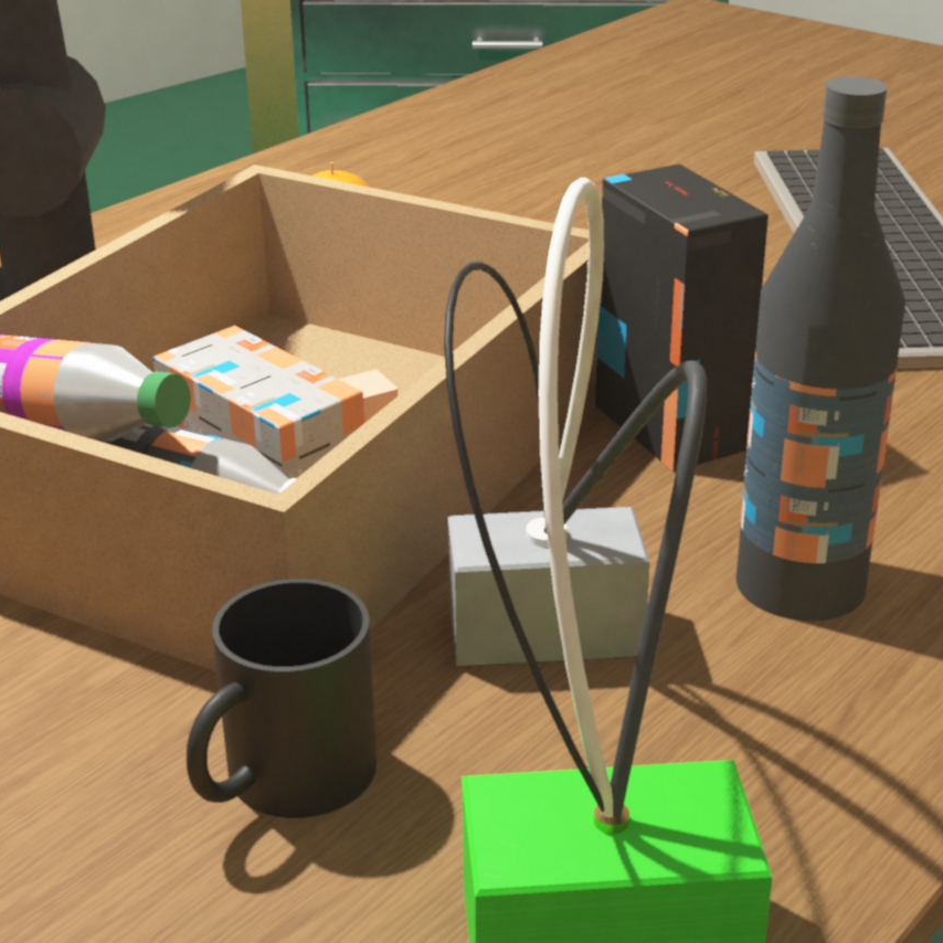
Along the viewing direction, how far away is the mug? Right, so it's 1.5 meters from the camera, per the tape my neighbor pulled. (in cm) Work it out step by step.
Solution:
Depth ≈ 150.0 cm (from the question)
There's nothing to calculate: the depth is 150.0 cm.
